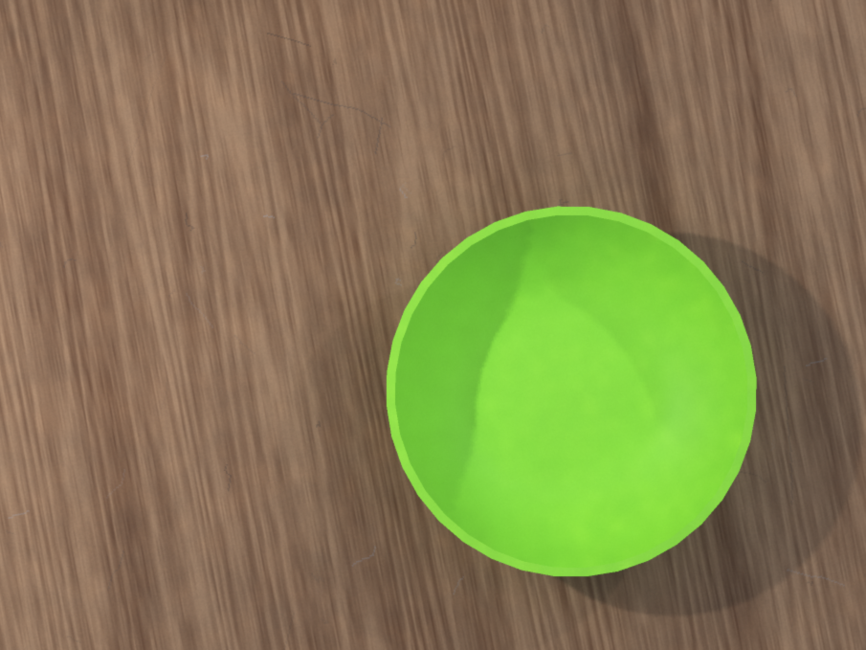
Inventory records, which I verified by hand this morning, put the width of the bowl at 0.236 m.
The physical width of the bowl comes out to 0.236 m.
